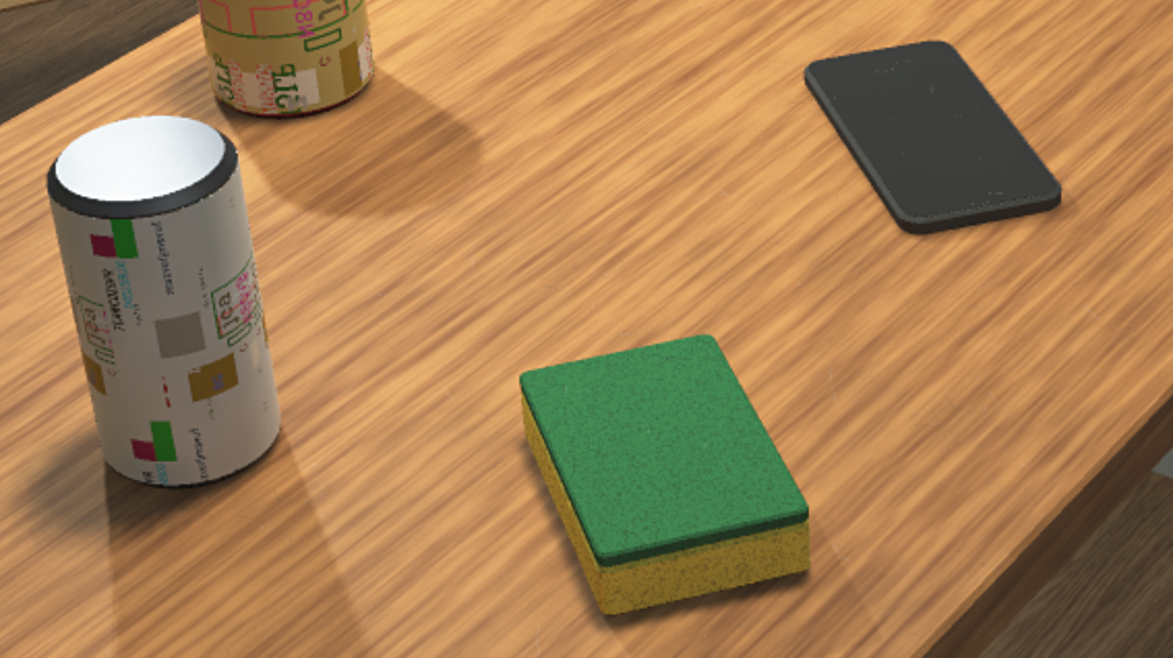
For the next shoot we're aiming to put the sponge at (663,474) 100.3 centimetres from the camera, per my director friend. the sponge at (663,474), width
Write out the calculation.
Distance from the camera: about 93.0 cm
Edge pixels: (552, 497), (774, 445)
Apparent size = sqrt((774 - 552)^2 + (497 - 445)^2) = 228 px
Focal length: about 2700 px
Real size = distance from the camera * apparent size / focal length = 93.0 * 228 / 2700 = 7.9 cm
